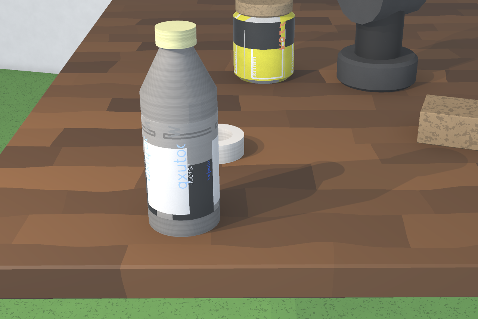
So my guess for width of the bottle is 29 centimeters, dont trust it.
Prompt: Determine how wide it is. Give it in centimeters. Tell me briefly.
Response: Just about 5.7 cm.

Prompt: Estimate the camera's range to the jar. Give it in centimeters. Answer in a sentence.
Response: I'd say 85.1 cm.

